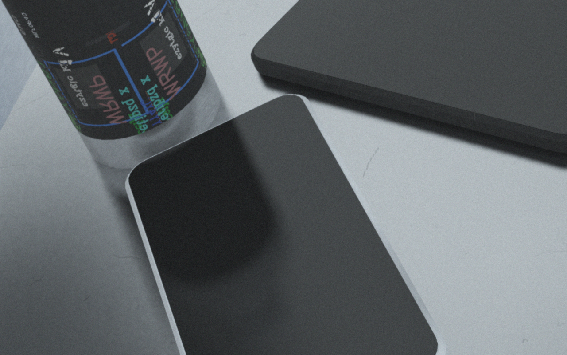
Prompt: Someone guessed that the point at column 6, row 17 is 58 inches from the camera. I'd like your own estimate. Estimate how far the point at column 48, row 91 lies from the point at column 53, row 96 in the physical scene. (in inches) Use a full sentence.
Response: In the real scene, the point at column 53, row 96 and the point at column 48, row 91 are separated by 0.2 inches, point to point.

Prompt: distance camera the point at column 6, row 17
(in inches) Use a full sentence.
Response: Seen from the camera, the point at column 6, row 17 lies at a depth of 78.3 inches.

